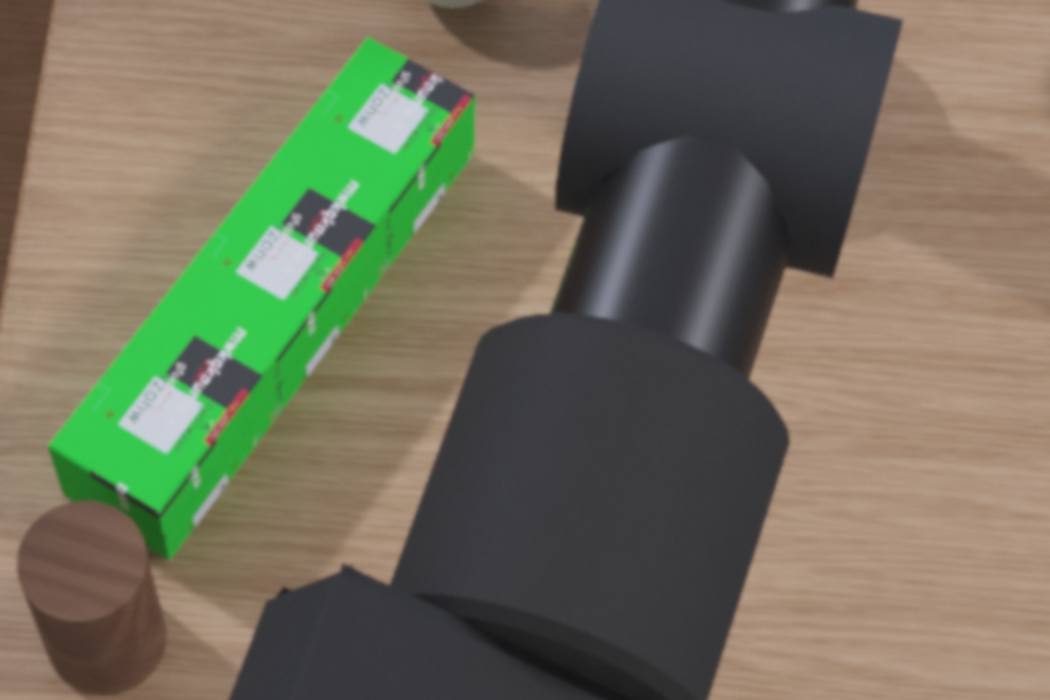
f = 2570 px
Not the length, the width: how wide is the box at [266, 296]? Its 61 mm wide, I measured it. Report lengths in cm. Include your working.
Actual size = 6.1 cm, as given
There's nothing to calculate: the width is 6.1 cm.
